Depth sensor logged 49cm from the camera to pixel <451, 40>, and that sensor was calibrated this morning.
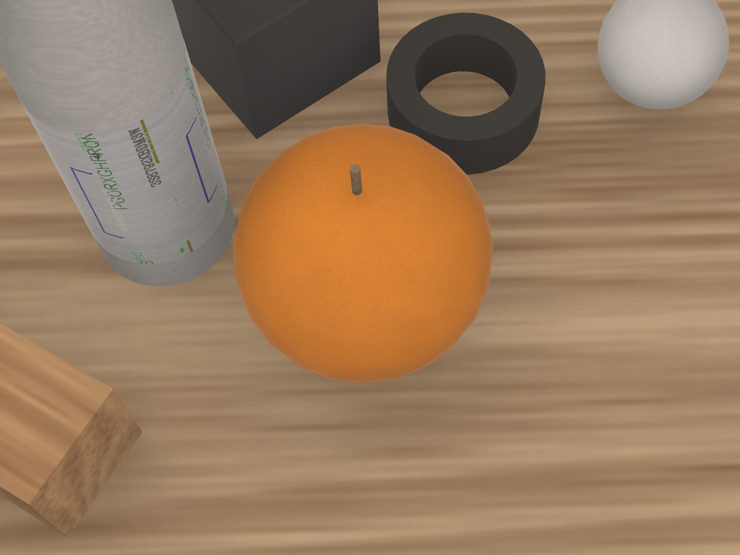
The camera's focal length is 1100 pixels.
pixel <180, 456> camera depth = 43.1cm
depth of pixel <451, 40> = 49cm
